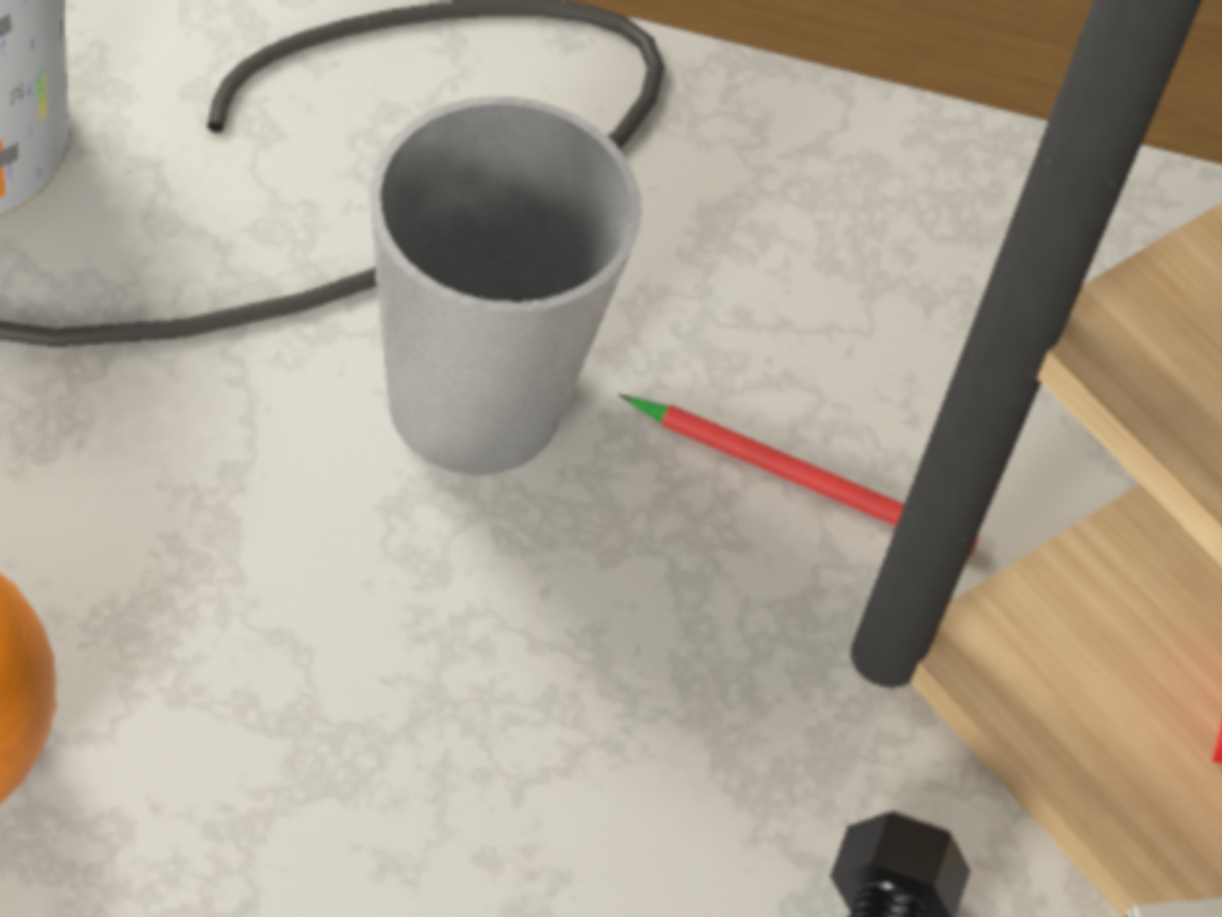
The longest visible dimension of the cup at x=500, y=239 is 11 cm.
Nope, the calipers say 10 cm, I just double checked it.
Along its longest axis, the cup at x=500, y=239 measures 10 cm.
